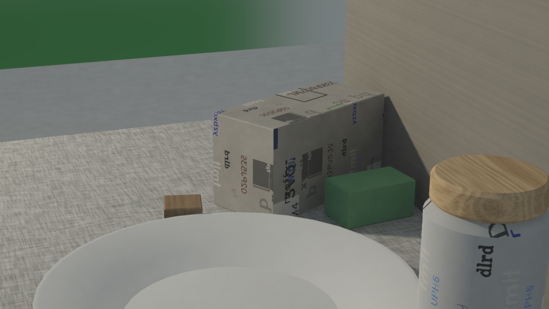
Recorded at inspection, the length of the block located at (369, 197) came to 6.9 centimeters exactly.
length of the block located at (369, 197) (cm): 6.9
